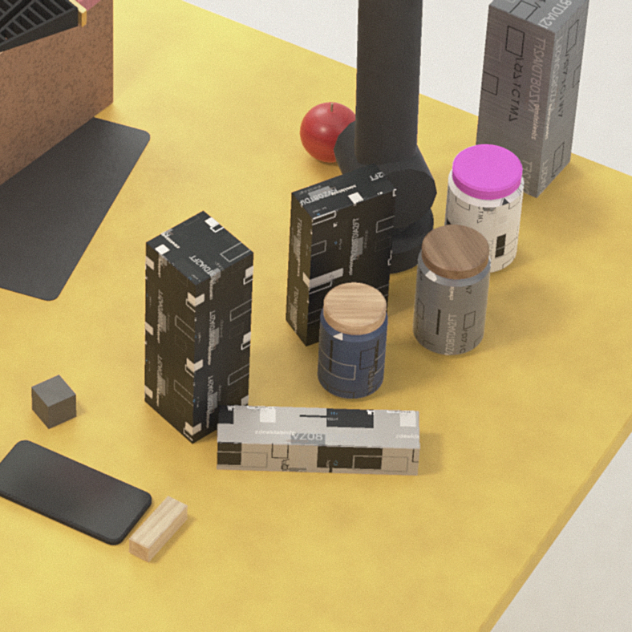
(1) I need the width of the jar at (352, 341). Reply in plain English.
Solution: Close to 0.06 m.
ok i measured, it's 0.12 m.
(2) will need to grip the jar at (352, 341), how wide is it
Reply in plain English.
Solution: Based on your figure, 0.12 m.
